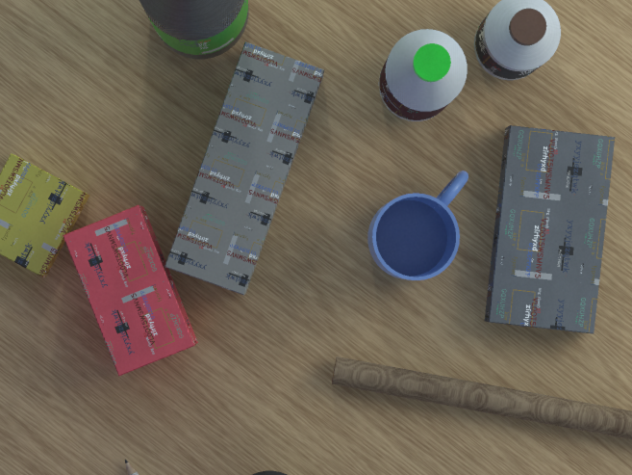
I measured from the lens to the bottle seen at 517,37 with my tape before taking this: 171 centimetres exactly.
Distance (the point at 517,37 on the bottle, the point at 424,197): 16 centimetres
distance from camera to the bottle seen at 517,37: 171 centimetres
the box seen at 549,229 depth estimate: 181 centimetres
